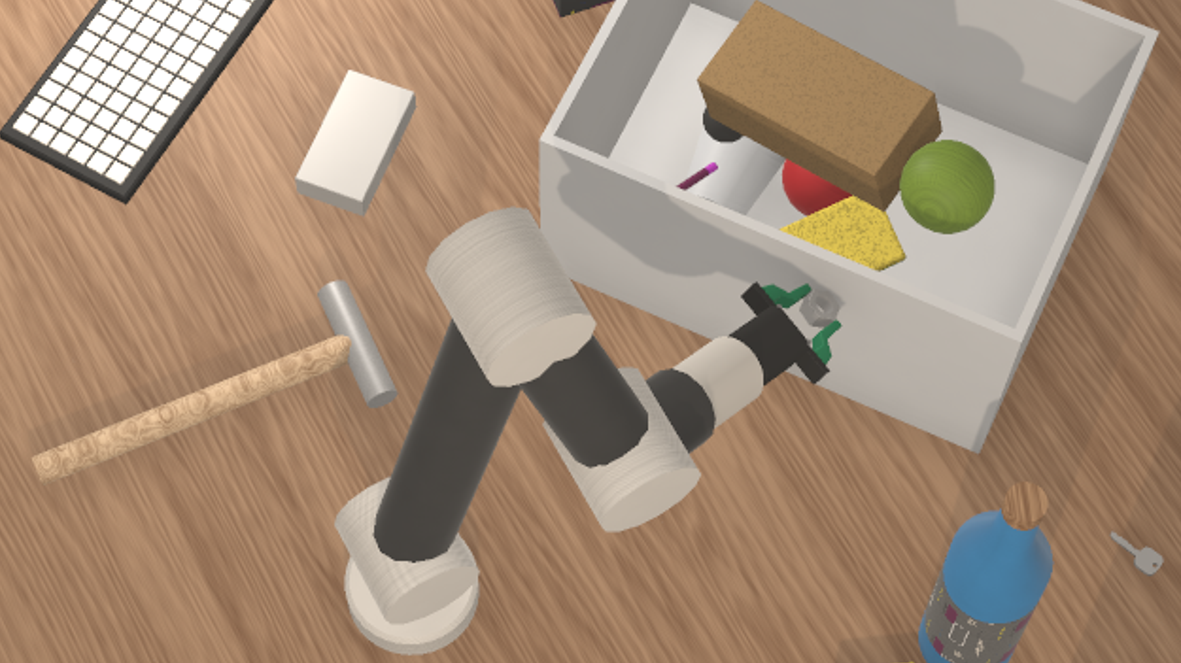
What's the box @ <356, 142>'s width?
~0.2 ft
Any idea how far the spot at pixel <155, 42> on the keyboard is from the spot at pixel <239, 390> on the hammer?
~1.1 ft
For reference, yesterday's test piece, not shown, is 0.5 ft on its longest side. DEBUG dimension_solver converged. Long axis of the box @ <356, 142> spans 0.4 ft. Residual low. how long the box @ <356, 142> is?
0.4 ft
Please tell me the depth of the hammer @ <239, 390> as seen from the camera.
~7.2 ft
